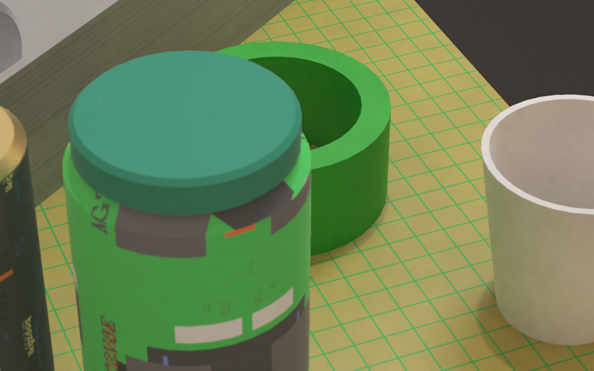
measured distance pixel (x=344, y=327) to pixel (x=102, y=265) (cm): 16.2
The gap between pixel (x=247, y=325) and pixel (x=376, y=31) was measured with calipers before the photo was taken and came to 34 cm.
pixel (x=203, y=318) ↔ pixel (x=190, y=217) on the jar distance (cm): 4.1
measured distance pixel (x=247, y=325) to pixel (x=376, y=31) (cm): 34
